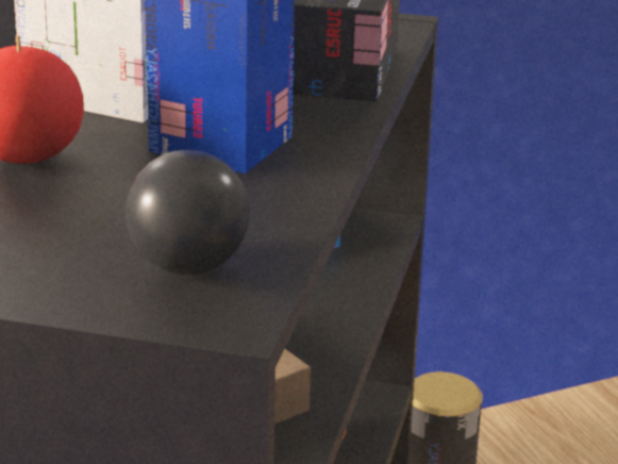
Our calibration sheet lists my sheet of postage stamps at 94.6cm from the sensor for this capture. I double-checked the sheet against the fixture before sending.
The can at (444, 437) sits 147.2cm from the camera.
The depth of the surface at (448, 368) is 286.9cm.
